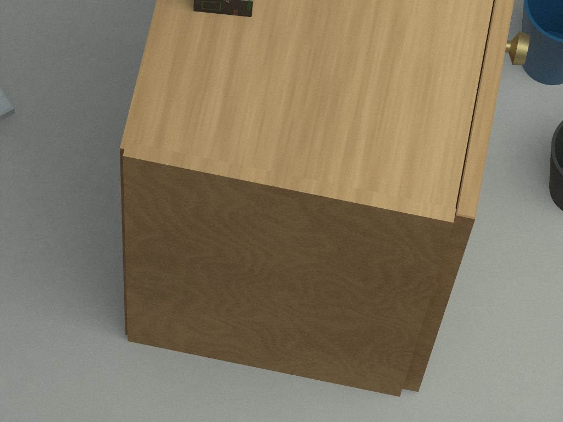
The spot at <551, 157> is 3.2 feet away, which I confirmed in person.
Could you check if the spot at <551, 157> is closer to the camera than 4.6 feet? yes
